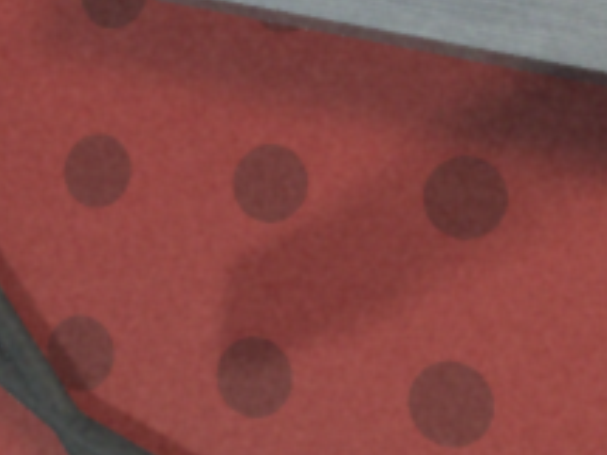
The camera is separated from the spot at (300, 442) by 19 cm.
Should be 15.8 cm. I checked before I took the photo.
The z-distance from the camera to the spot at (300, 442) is 15.8 cm.
